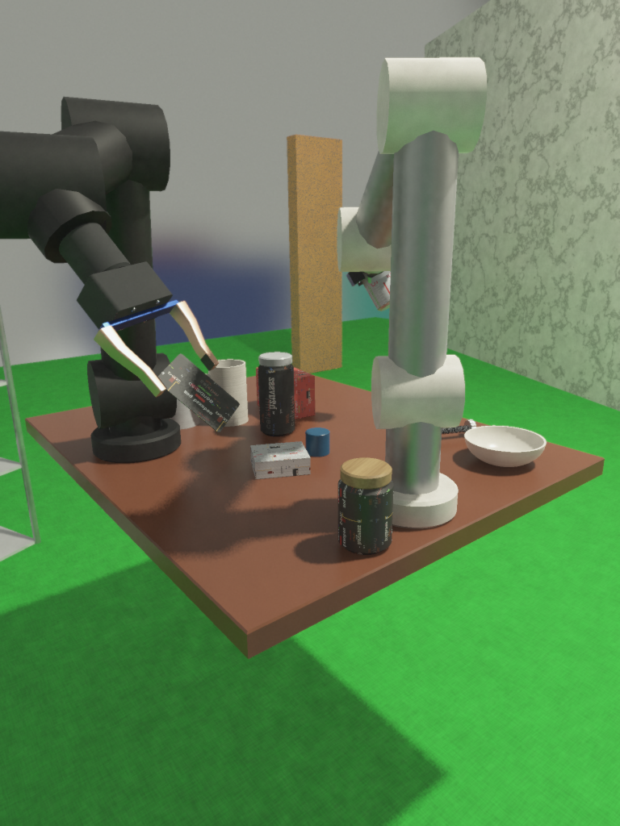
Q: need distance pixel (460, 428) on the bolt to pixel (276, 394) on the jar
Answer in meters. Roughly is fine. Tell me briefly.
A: Somewhere around 0.32 m.
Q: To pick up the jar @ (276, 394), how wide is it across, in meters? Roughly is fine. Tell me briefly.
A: It measures about 0.06 m.
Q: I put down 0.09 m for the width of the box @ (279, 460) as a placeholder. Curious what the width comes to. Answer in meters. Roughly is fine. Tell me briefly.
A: Roughly 0.08 m.
